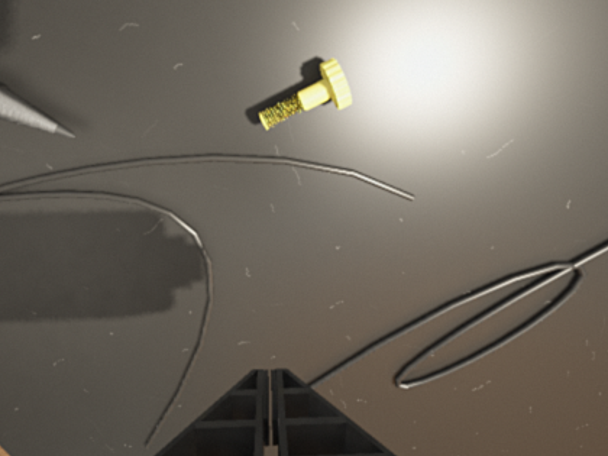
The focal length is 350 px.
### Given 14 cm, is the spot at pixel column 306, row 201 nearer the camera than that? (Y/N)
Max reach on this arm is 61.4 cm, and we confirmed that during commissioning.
N

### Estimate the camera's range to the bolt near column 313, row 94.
13.9 cm

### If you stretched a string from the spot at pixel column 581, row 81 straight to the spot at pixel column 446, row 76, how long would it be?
6.2 cm

